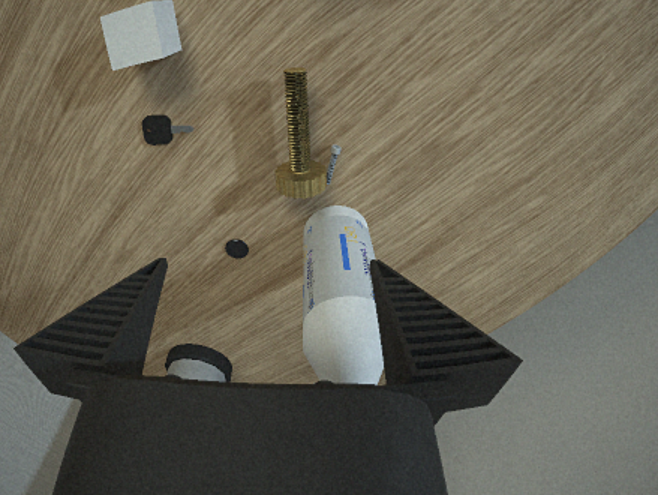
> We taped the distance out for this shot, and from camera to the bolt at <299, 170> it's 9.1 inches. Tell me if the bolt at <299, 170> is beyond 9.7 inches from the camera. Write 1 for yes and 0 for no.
0
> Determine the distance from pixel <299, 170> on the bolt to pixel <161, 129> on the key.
~4.1 inches
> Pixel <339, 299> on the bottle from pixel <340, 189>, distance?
~3.9 inches
